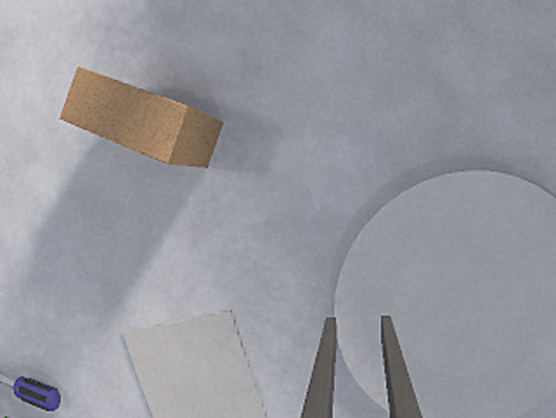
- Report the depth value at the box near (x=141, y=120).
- 11.8 inches.
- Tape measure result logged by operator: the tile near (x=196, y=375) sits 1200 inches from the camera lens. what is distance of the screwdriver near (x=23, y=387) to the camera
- 16 inches.
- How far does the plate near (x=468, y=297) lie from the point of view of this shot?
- 14 inches.
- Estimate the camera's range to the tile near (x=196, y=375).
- About 15.5 inches, going by the photo. Is 1200 inches a typo?
